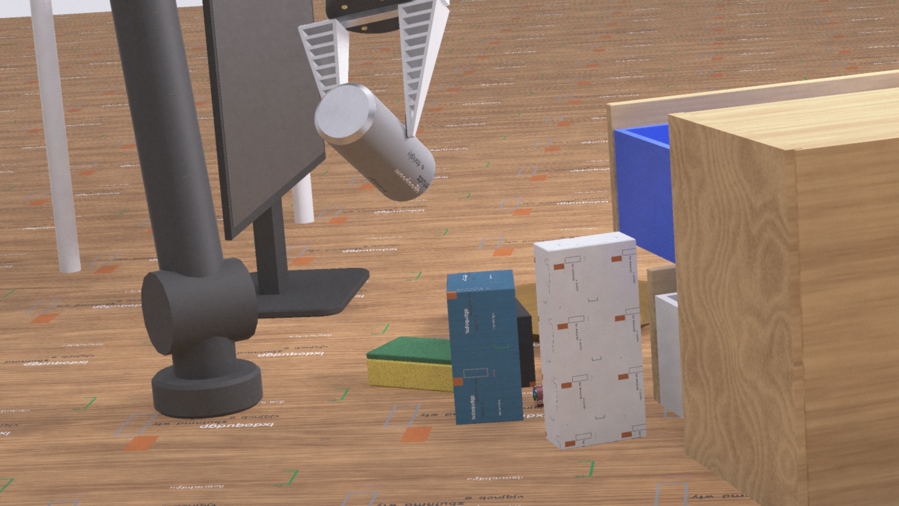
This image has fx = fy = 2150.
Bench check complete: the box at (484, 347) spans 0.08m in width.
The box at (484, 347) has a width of 0.08m.
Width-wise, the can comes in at 0.06m.
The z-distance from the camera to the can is 2.11m.
